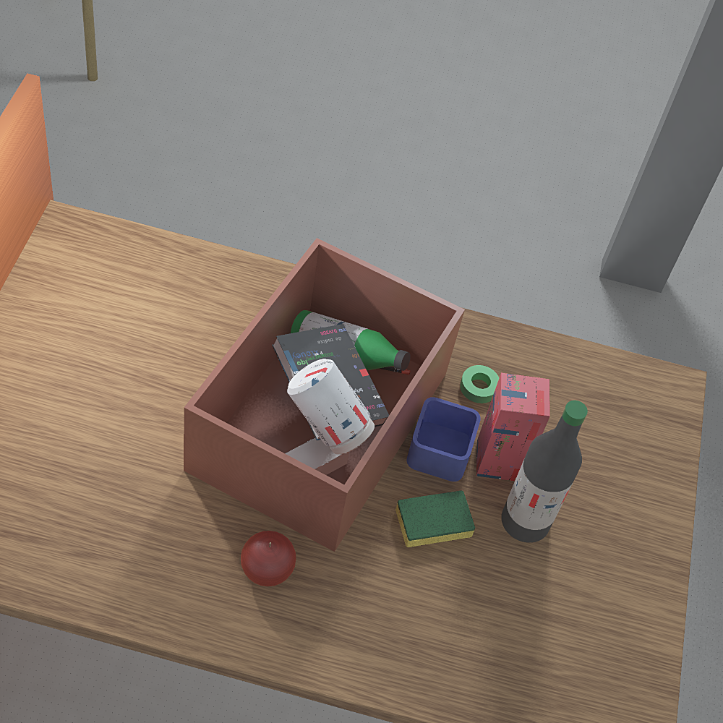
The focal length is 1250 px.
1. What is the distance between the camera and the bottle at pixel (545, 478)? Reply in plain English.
Around 1.73 m.
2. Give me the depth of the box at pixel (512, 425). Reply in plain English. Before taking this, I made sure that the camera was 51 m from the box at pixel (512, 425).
Roughly 1.81 m. The 51 m figure must have the wrong number or unit.
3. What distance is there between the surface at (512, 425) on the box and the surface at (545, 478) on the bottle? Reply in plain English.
0.11 m or so.
